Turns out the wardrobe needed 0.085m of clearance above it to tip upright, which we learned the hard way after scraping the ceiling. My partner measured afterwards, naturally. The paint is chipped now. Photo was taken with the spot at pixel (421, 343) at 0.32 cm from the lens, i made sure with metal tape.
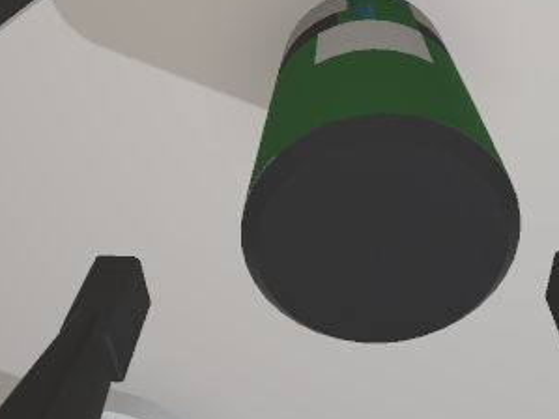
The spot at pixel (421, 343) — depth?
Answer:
It looks closer to 0.321m, so I'd double-check that 0.32 cm.
